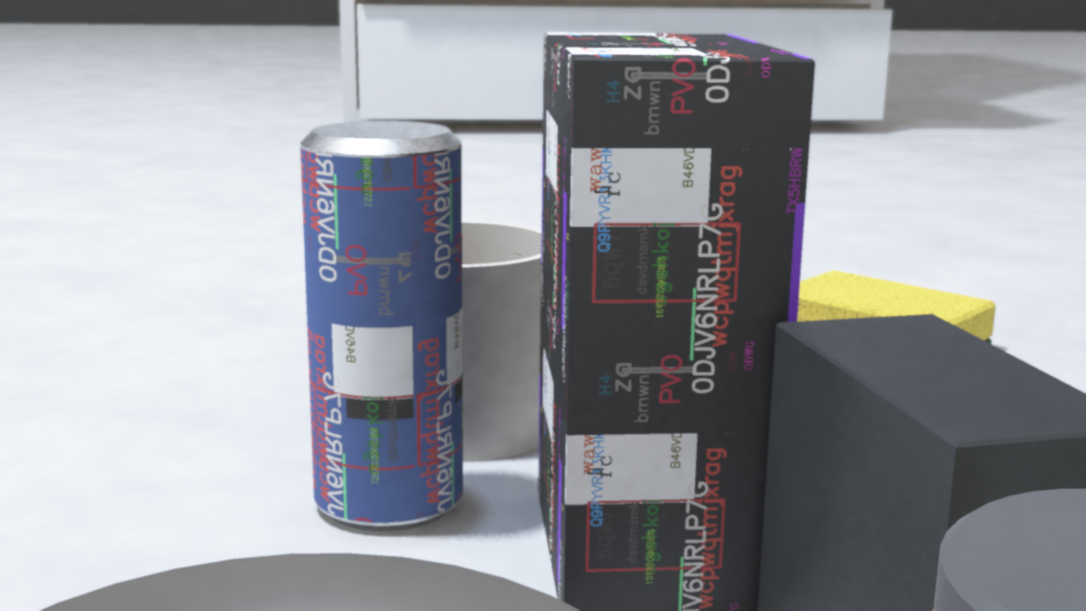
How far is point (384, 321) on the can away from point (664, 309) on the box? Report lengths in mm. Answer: 106
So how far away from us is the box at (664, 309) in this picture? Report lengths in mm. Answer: 346
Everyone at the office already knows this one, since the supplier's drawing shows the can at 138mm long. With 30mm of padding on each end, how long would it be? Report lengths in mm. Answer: 198
